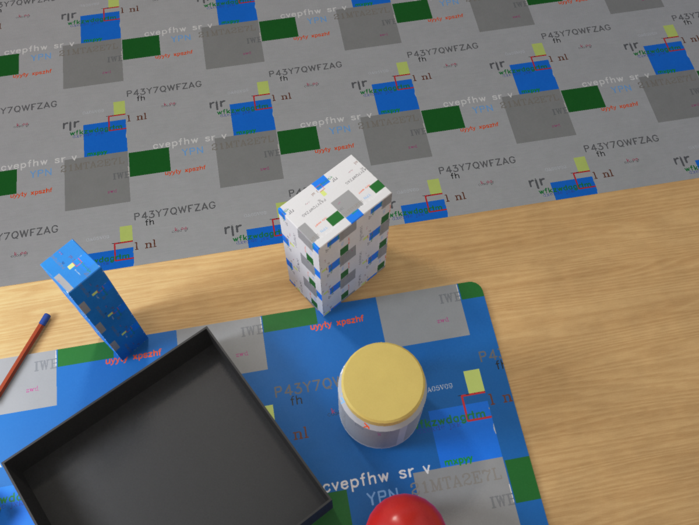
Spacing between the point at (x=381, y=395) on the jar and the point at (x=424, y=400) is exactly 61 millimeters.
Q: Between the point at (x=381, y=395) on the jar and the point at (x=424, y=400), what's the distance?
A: 61 millimeters
